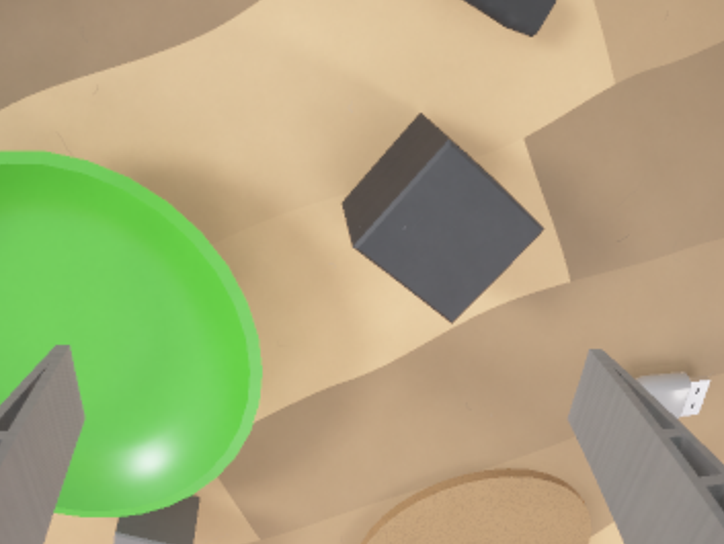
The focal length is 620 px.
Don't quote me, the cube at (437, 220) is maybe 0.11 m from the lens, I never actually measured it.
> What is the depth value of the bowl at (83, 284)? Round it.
0.15 m
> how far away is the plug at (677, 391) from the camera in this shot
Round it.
0.18 m
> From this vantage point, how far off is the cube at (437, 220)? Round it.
0.12 m
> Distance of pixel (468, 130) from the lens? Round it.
0.15 m
